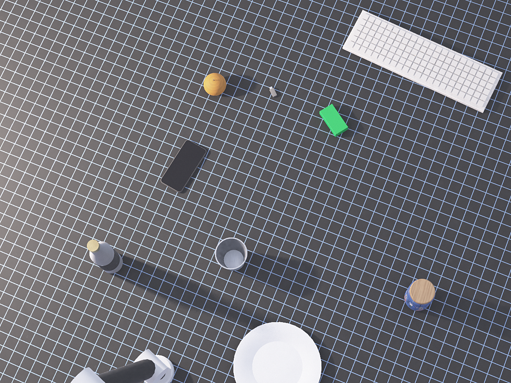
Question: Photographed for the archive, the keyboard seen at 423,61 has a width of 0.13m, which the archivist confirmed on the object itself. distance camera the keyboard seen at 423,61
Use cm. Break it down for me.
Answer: Real size ≈ 13.0 cm (from the question)
Endpoints: (413, 80), (431, 40)
Size in the image = √((431 - 413)² + (80 - 40)²) = 44 px
Focal length ≈ 930 px
Distance = focal length · real size / size in the image = 930 · 13.0 / 44 = 274.8 cm
